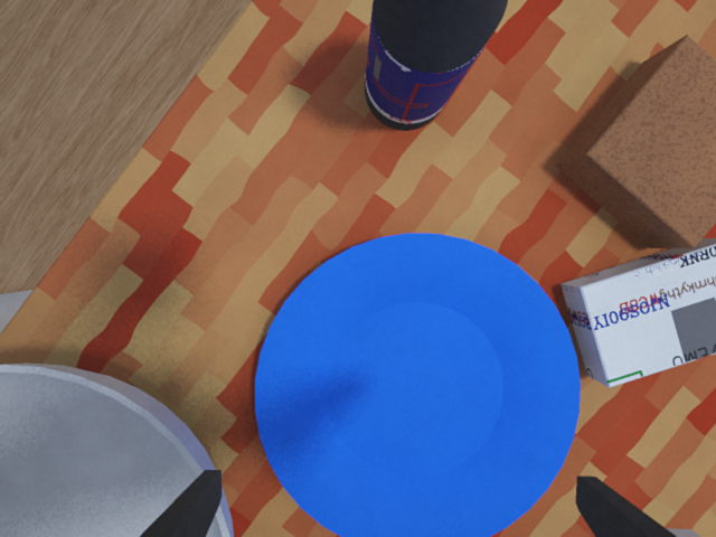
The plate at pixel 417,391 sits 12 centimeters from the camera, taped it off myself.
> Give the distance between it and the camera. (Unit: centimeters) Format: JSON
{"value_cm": 12}
